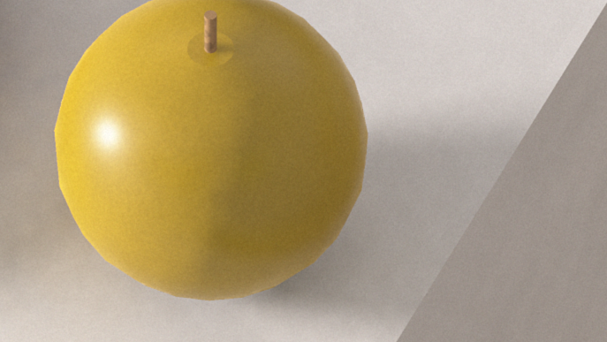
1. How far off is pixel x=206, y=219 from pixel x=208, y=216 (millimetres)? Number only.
1
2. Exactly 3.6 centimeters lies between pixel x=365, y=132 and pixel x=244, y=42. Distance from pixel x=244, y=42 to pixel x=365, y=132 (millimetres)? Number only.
36
